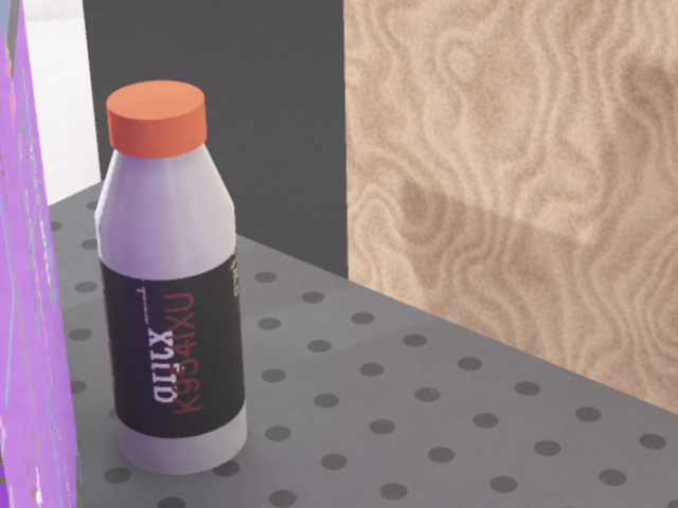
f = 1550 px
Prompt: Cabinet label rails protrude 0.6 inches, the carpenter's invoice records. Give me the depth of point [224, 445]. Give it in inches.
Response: 20.6 inches

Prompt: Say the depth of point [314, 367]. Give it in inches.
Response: 22.7 inches

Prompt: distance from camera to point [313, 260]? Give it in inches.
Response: 68.3 inches

